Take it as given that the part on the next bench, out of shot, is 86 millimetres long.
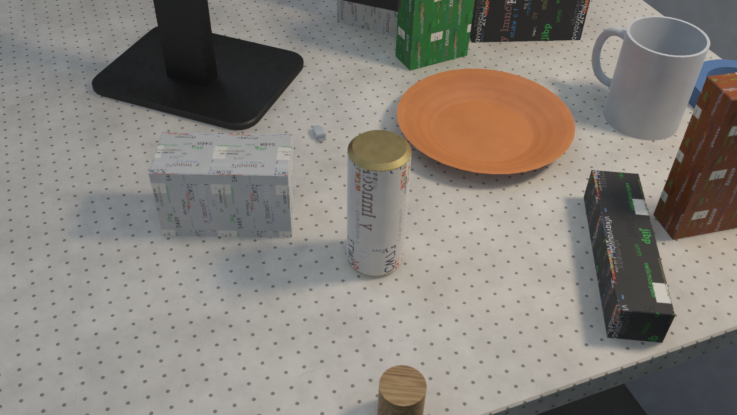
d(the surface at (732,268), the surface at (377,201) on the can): 354 millimetres.
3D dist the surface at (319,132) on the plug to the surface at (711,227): 418 millimetres.
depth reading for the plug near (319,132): 835 millimetres.
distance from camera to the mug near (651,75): 800 millimetres.
